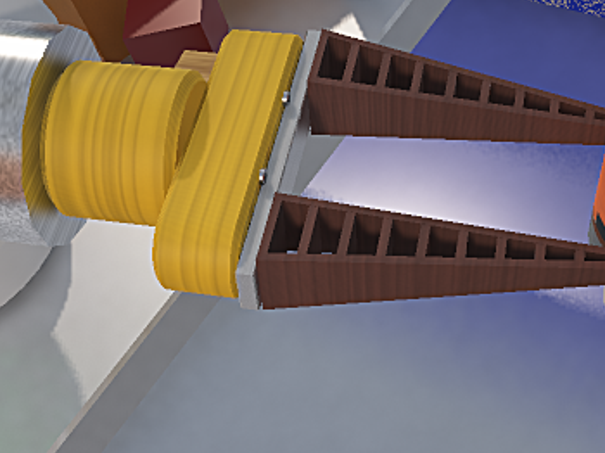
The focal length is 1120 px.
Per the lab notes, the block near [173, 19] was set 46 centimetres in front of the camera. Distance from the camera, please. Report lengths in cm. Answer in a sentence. The depth is 46 cm.
